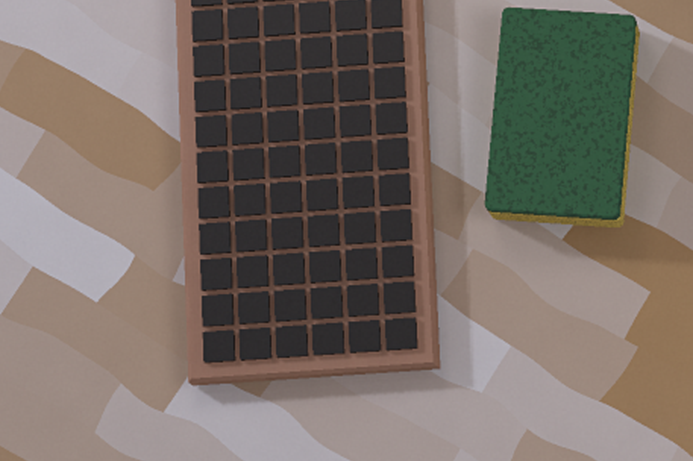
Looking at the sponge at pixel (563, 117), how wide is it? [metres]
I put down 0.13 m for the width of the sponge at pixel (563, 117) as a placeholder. 0.07
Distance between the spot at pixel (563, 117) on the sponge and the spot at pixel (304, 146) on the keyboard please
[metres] 0.14
